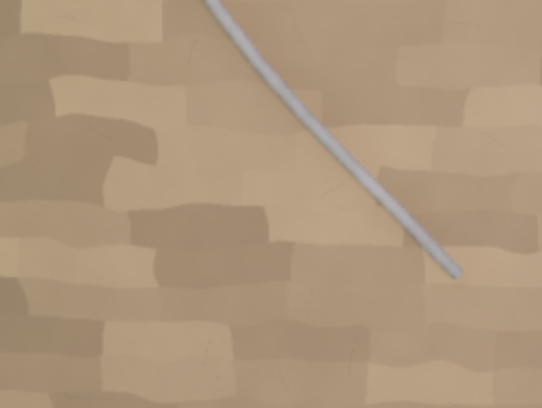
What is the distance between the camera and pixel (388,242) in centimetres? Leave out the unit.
39.1

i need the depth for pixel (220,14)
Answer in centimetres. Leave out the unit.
37.2

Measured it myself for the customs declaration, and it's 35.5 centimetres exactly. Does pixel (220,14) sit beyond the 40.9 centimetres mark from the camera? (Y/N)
N.

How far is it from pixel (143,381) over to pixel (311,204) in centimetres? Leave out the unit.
10.2

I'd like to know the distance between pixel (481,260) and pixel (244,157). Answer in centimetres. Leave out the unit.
10.4

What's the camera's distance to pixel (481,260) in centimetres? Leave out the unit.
37.1

